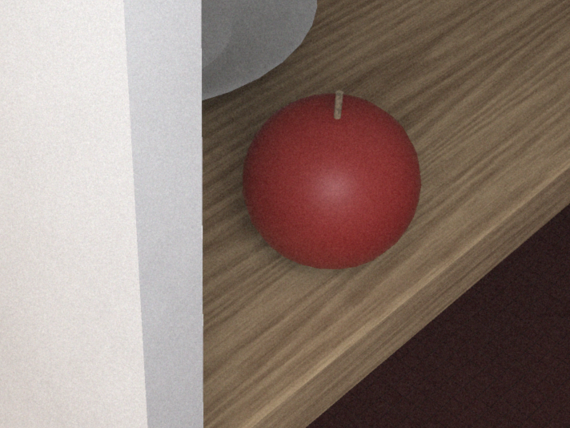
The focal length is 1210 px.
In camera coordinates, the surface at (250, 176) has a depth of 41.1 cm.
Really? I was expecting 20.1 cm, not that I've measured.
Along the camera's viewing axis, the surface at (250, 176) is 41.1 cm out.
